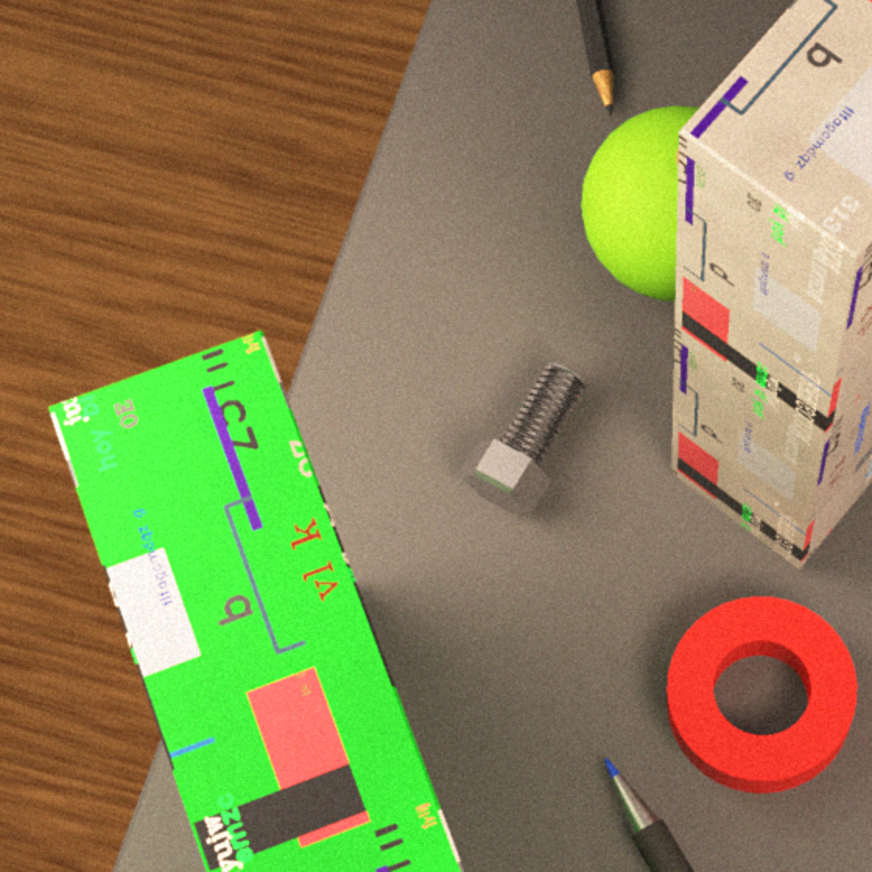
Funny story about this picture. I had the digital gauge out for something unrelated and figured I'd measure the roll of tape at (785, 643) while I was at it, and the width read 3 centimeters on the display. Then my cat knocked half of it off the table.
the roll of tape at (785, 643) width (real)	3 centimeters
